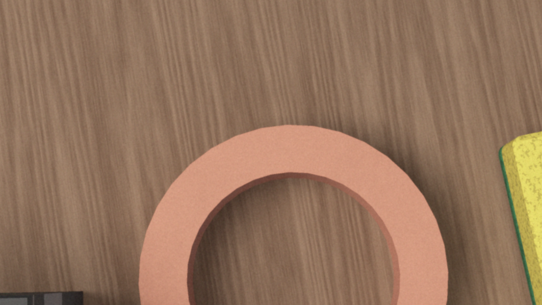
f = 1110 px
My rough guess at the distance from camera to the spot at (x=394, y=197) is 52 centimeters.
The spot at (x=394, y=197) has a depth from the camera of 40 centimeters.
